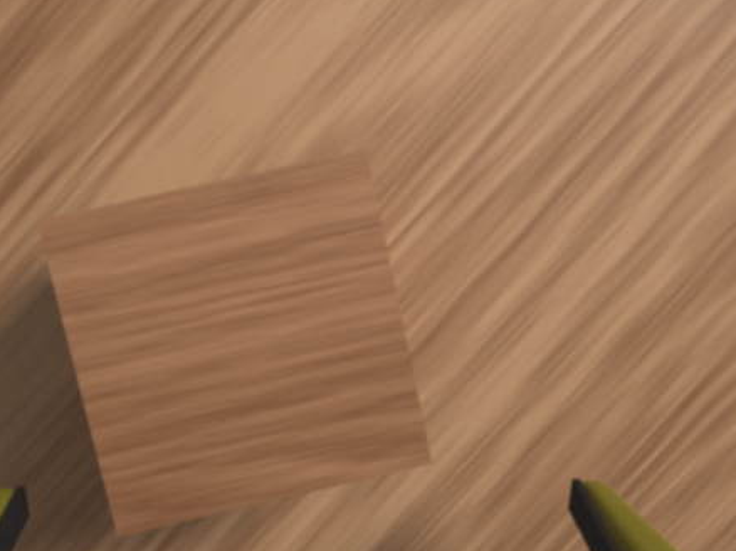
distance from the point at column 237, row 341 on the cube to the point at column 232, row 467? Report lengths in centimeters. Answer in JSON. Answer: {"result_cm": 1.5}
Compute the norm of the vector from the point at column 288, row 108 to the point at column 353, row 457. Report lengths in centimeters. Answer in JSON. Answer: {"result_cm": 6}
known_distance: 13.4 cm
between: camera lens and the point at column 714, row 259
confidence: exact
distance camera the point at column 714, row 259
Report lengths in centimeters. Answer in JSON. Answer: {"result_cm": 13.4}
